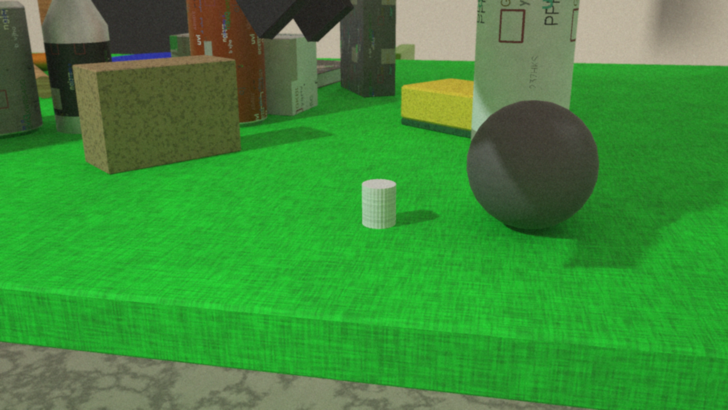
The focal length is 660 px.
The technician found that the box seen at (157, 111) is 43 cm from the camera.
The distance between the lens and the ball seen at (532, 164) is 29 cm.
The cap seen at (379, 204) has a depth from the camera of 32 cm.
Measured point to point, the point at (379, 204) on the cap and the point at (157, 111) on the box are 19 cm apart.
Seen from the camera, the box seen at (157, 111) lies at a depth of 43 cm.
